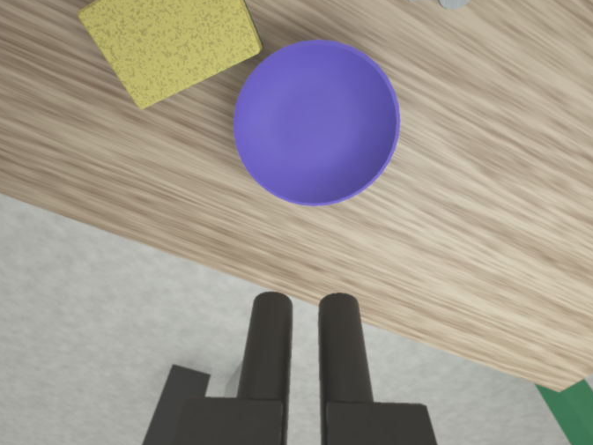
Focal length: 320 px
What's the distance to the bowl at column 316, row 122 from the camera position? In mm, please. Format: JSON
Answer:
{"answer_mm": 283}
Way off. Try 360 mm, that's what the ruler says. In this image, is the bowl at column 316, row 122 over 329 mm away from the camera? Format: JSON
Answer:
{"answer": true}
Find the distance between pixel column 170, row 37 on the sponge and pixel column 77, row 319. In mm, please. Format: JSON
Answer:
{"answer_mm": 2206}
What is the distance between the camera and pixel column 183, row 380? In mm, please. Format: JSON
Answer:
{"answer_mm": 2132}
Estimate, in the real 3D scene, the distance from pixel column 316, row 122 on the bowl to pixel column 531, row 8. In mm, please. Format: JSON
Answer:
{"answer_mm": 221}
